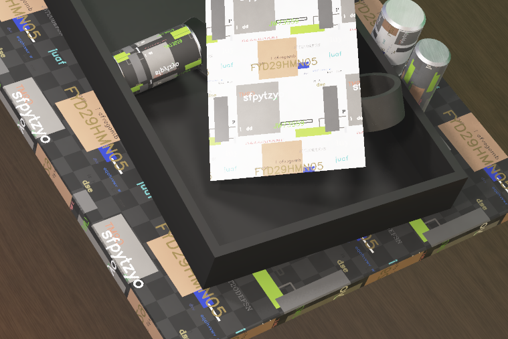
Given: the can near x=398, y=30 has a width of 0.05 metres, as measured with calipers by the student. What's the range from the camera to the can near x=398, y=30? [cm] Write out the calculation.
True size ≈ 5.0 cm (given)
Edges: (375, 24), (415, 42)
Apparent size = √((415 − 375)² + (42 − 24)²) = 44 px
Focal length ≈ 1510 px
Depth = focal length × true size / apparent size = 1510 × 5.0 / 44 = 171.6 cm
